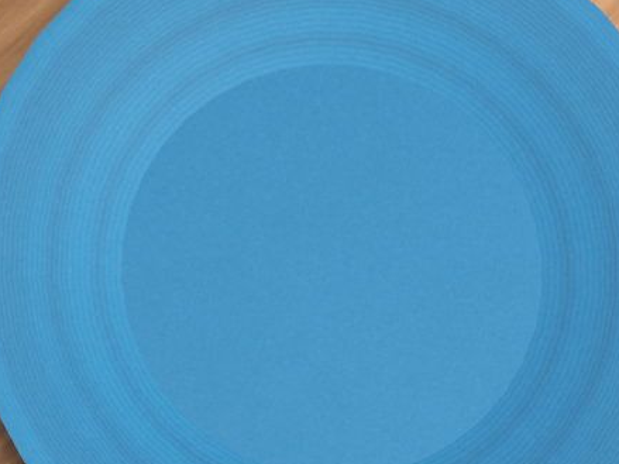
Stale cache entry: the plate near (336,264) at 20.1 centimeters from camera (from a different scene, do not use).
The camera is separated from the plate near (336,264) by 101.8 centimeters.
